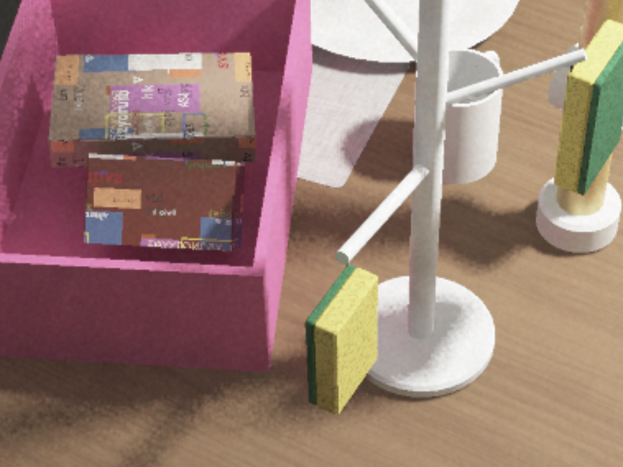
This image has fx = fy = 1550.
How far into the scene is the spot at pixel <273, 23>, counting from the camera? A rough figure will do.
1.5m
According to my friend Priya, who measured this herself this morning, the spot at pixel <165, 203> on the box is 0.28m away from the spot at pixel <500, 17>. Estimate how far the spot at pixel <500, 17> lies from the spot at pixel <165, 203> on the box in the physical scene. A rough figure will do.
0.28m
